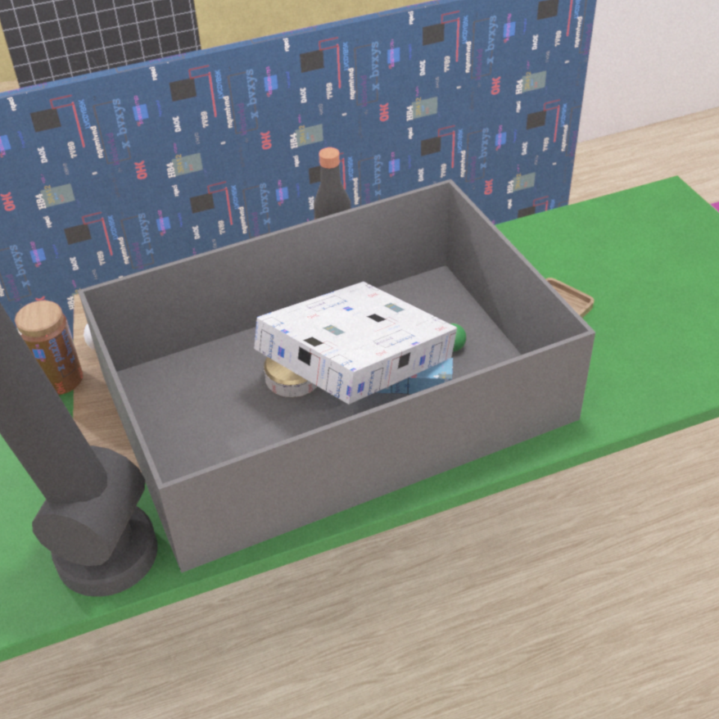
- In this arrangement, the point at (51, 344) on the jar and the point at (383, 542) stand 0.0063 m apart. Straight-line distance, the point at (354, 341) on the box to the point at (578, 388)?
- 0.32 m
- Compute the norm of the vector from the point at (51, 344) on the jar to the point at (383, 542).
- 0.0063 m can't be right. It looks like about 1.18 m.
